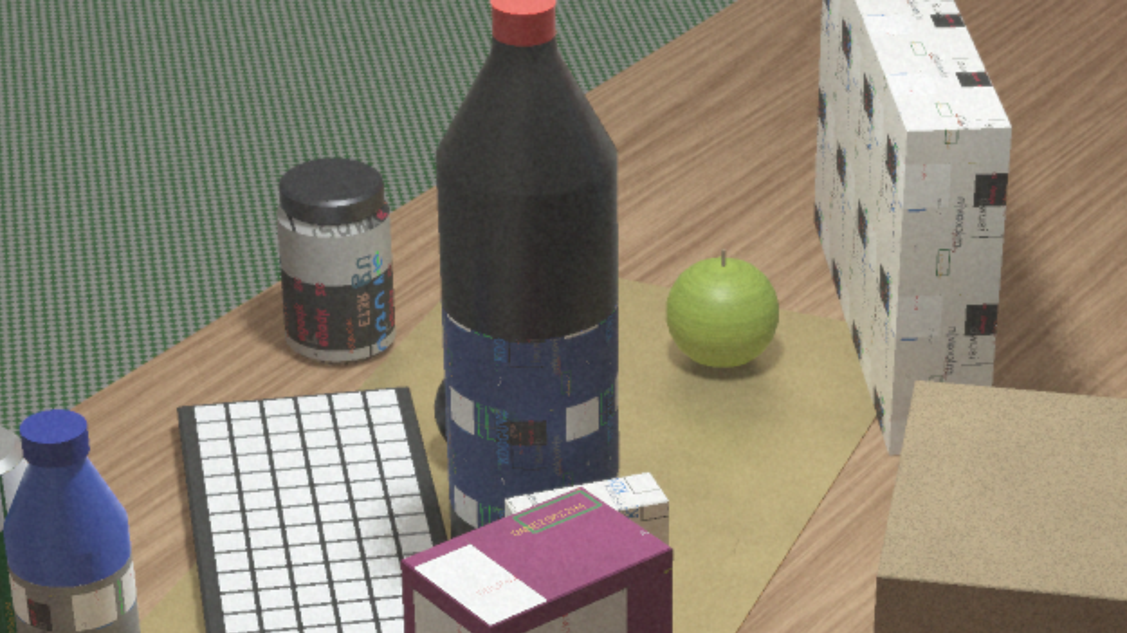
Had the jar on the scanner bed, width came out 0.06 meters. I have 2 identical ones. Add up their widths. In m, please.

That would be 0.12 meters.

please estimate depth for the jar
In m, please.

That's 1.69 meters.

